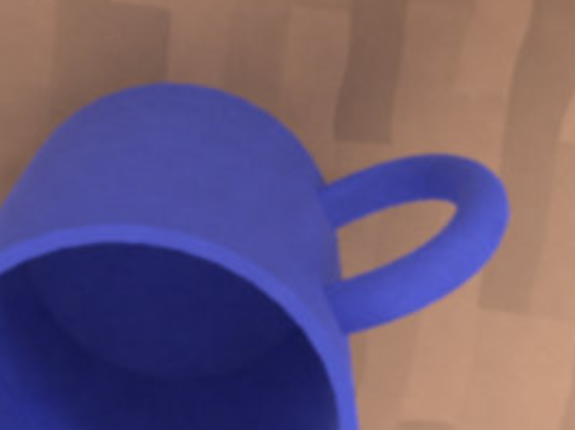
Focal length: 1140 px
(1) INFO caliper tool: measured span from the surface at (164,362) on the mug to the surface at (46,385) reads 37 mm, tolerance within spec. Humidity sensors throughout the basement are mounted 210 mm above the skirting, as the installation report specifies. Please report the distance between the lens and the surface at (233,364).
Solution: approximately 288 mm
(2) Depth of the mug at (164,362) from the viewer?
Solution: approximately 288 mm
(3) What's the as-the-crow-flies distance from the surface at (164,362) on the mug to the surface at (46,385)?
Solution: 37 mm
